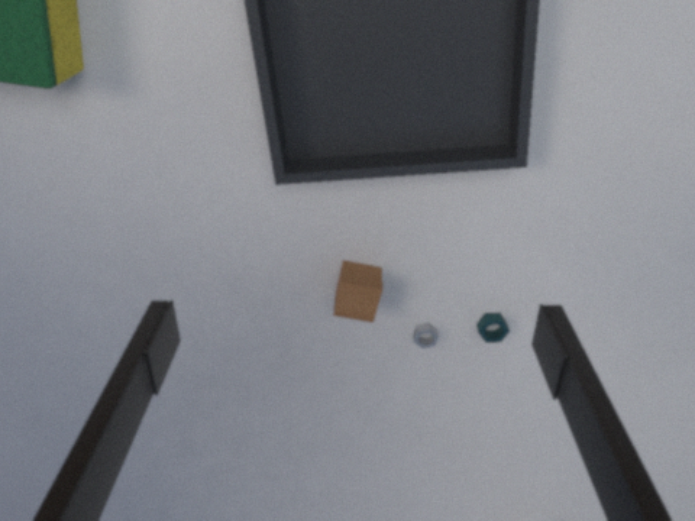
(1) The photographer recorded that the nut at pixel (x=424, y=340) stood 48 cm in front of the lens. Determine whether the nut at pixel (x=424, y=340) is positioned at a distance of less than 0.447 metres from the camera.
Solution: no
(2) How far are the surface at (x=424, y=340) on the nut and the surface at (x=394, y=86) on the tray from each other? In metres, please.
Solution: 0.212 metres
